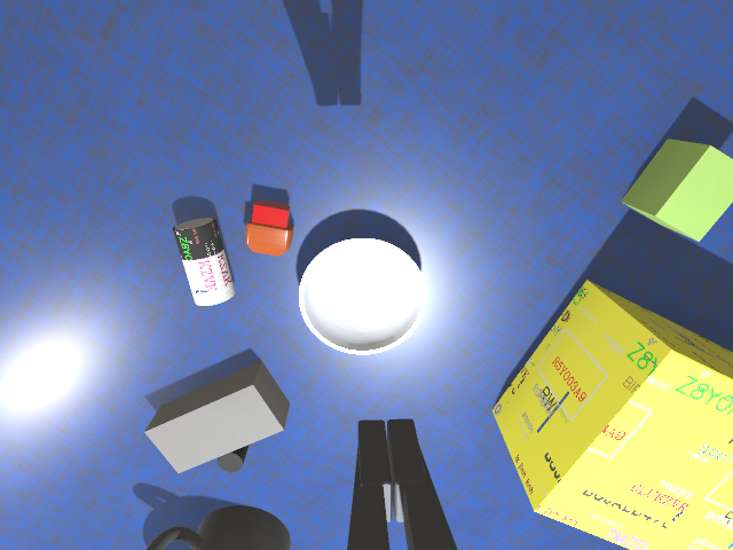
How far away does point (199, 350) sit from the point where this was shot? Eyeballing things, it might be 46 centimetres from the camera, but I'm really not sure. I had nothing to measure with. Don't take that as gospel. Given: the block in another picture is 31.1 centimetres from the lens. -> 32.8 centimetres.
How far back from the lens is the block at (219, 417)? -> 31.4 centimetres.
